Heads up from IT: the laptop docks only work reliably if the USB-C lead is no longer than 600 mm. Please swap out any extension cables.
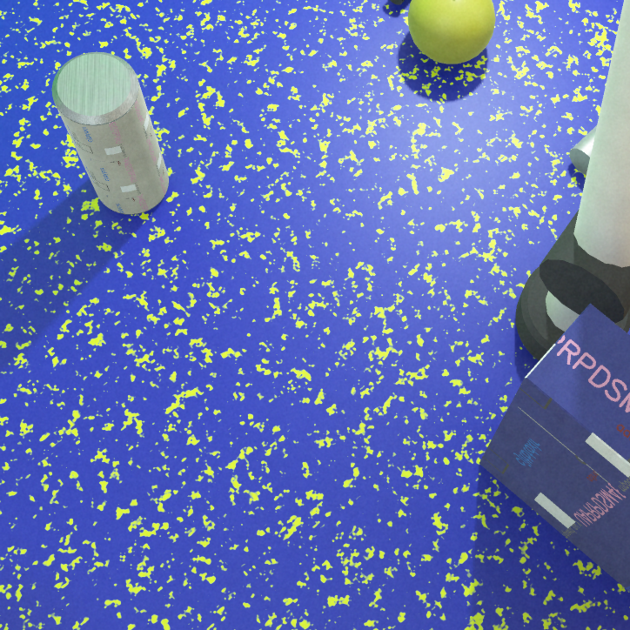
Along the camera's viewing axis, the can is 676 mm out.
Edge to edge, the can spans 52 mm.
